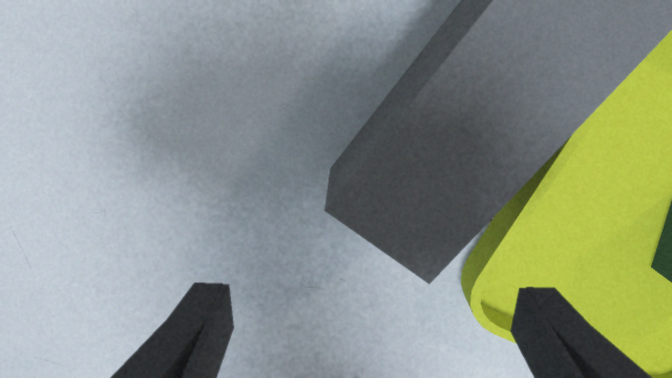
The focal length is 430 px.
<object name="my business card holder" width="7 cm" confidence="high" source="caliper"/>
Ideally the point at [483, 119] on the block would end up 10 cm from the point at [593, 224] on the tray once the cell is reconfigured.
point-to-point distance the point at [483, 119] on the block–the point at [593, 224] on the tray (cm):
11
